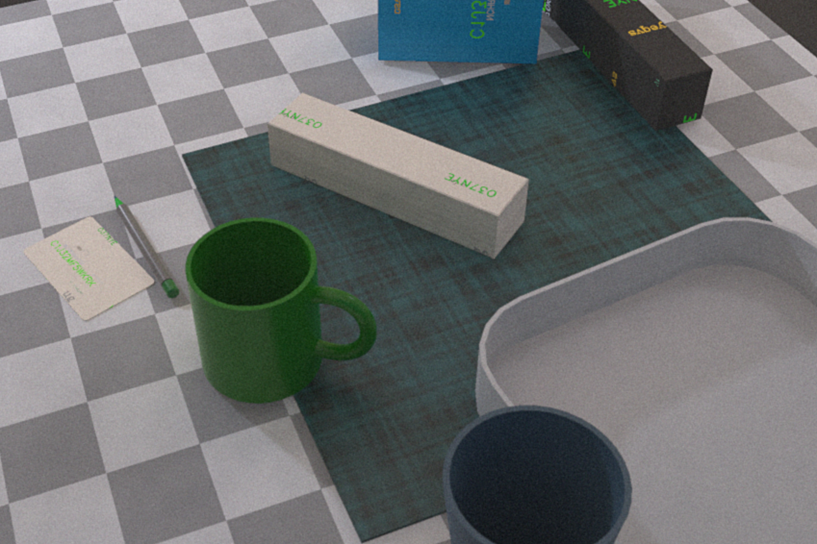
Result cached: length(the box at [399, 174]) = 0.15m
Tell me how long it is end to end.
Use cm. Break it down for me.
Physical size = 15.0 cm, as given
So the length is 15.0 cm.
